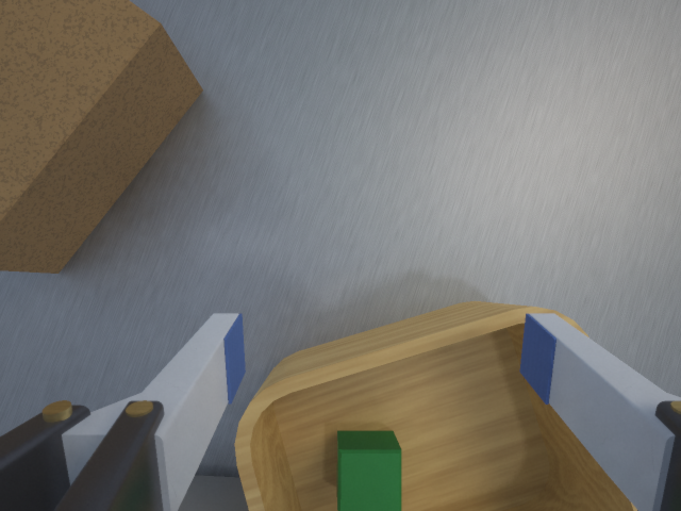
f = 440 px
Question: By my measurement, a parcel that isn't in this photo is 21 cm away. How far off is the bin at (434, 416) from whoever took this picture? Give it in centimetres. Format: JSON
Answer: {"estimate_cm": 21.2}

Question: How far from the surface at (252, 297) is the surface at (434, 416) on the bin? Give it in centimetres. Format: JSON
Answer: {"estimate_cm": 10.7}

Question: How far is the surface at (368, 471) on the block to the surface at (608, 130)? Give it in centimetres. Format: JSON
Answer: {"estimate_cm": 20.7}

